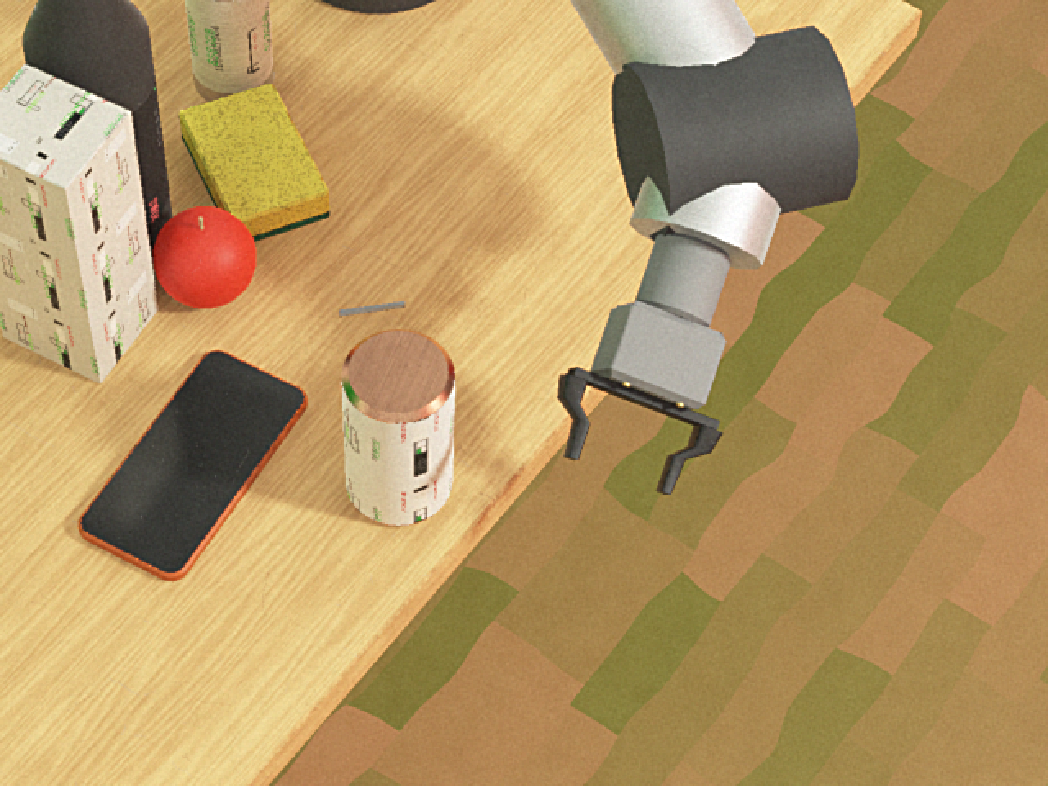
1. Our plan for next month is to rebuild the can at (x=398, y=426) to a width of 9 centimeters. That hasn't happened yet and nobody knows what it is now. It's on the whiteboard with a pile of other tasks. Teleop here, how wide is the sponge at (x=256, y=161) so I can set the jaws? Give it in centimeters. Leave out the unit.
7
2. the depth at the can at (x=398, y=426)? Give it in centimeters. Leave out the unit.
144
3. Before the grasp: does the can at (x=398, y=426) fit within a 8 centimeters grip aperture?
Yep.
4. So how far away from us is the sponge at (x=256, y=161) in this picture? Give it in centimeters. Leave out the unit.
166
